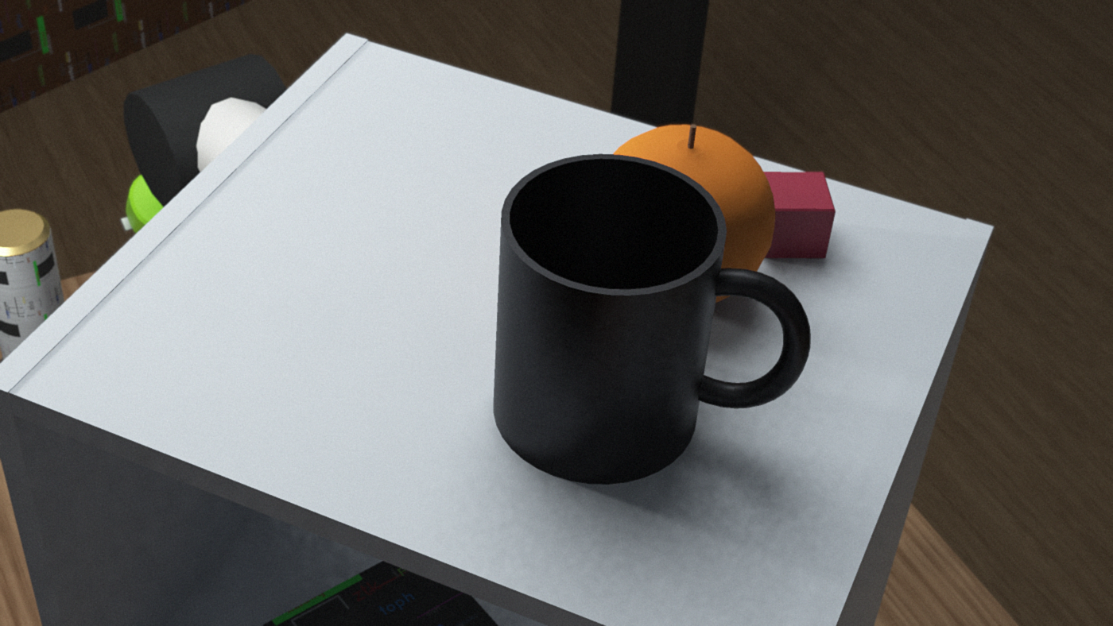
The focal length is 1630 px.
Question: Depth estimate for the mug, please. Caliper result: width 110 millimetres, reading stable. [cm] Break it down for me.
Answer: Actual span = 11.0 cm (given)
Endpoints: (496, 314), (809, 327)
Span in the image = √((809 - 496)² + (327 - 314)²) = 313 px
Distance = focal length × actual span / span in the image = 1630 × 11.0 / 313 = 57.3 cm
